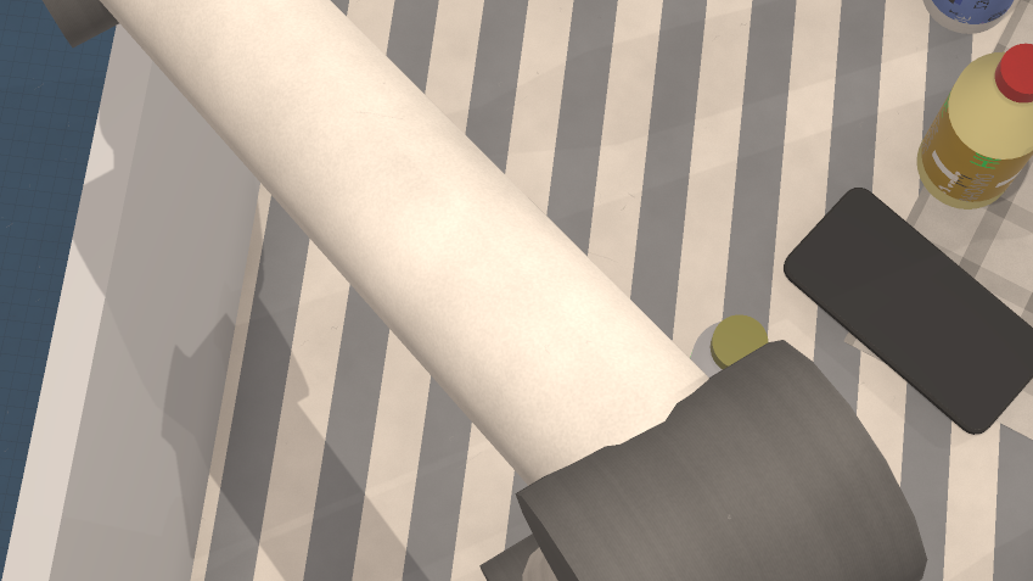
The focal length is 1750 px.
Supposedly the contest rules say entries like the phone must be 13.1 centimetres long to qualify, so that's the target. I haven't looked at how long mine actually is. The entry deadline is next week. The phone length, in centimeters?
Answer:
Roughly 15.8 cm.
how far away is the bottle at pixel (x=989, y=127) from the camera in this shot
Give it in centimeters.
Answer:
Roughly 98.5 cm.
